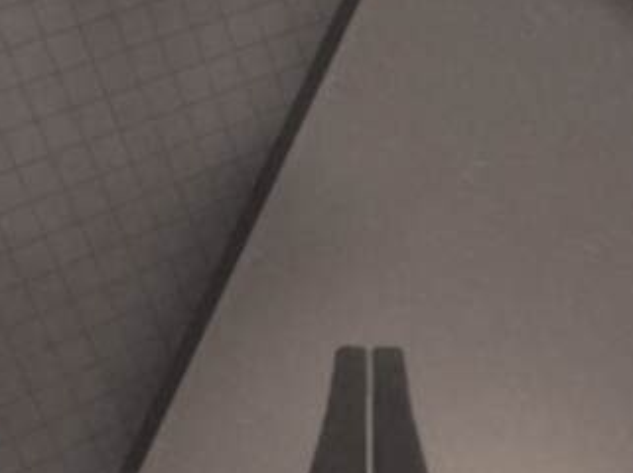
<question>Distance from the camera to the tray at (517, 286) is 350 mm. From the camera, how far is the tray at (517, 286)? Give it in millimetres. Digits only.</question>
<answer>350</answer>
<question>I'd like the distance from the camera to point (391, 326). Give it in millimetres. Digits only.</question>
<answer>330</answer>
